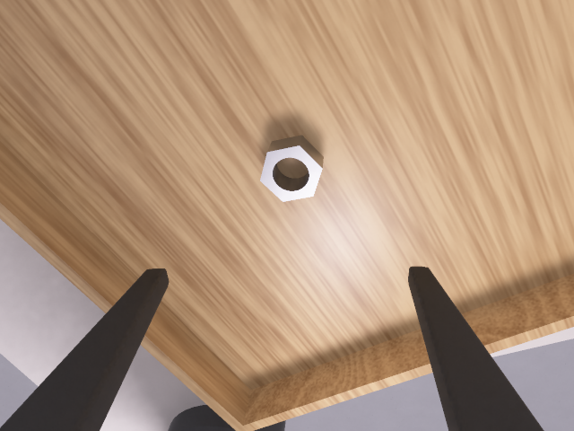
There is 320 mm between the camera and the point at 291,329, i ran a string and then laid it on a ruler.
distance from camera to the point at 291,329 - 320 mm
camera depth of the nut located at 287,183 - 247 mm
